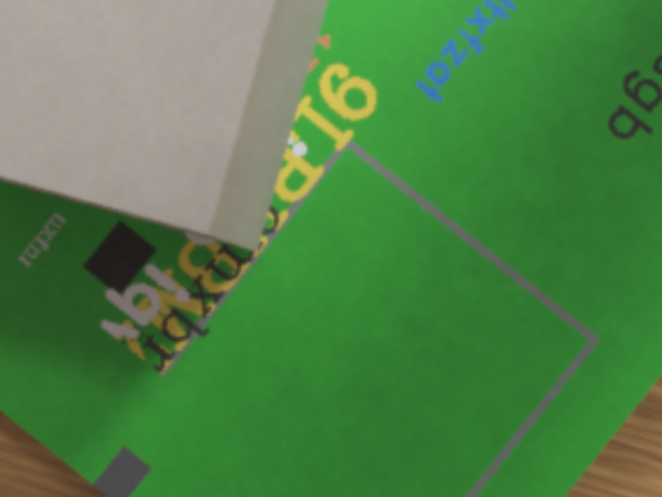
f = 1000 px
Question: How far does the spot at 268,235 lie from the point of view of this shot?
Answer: Somewhere near 208 mm.

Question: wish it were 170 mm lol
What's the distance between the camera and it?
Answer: Maybe 208 mm.

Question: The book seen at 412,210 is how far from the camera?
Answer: I'd say 207 mm.

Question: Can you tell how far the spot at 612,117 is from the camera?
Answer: Depth: 205 mm.

